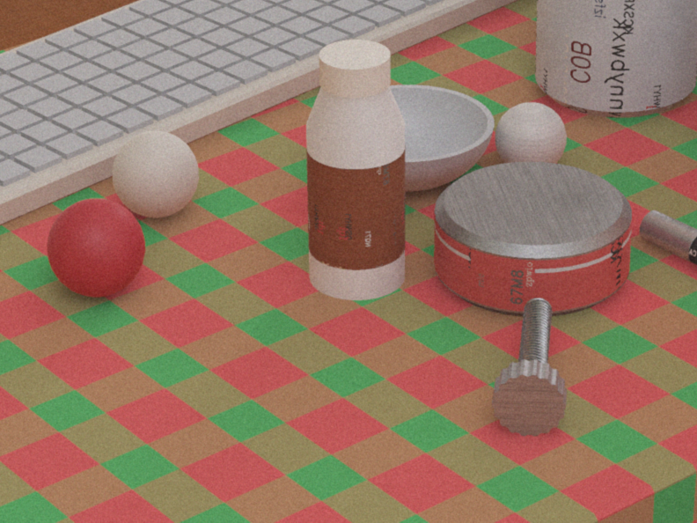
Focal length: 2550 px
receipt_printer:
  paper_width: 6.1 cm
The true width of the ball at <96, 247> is 4.2 cm.
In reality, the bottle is 4.1 cm wide.
